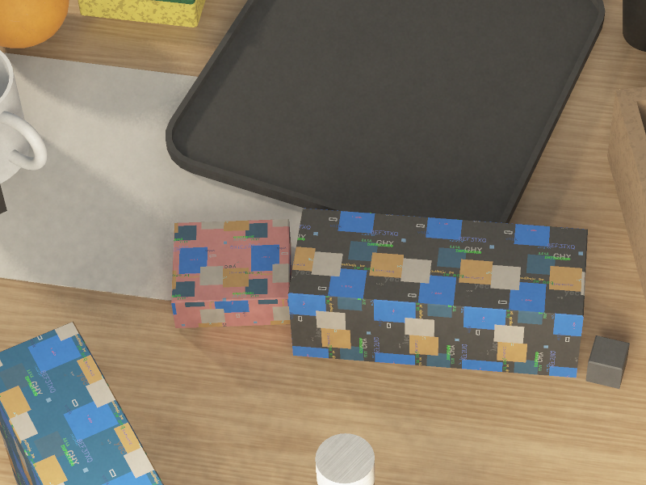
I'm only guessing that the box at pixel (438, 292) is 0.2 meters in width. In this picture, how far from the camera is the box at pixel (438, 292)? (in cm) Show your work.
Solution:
Real size ~ 10.5 cm
Opposite edges: (431, 365), (442, 218)
Size in the image = sqrt((442 - 431)**2 + (365 - 218)**2) = 147 px
Focal length ~ 1890 px
Distance from the camera = focal length * real size / size in the image = 1890 * 10.5 / 147 = 135.0 cm
